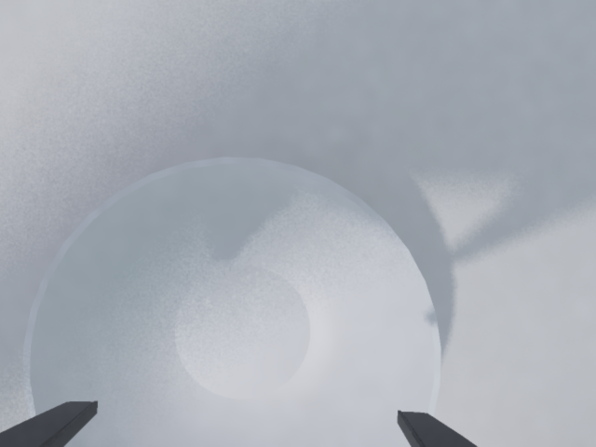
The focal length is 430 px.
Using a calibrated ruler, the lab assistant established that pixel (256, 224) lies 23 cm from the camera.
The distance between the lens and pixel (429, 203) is 25 cm.
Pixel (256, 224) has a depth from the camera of 23 cm.
